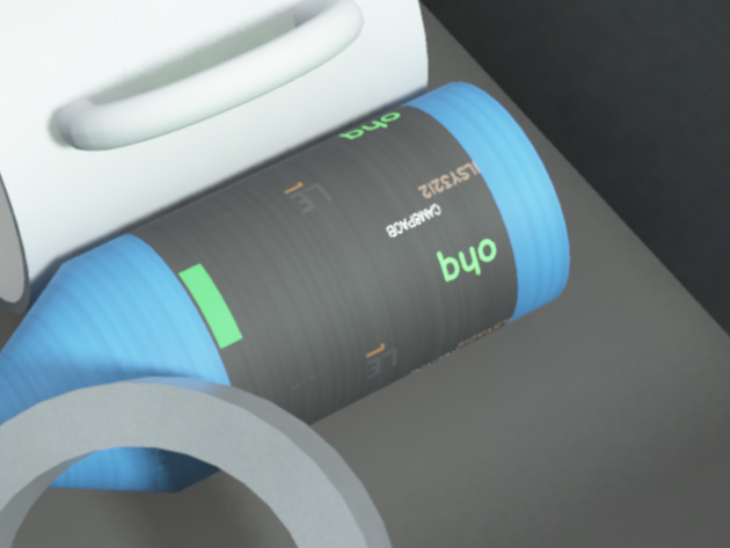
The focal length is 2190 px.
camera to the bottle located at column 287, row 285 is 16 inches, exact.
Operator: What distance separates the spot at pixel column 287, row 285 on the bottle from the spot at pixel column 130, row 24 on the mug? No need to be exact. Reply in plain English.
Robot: 2 inches
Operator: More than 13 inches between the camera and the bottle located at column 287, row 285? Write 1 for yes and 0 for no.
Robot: 1
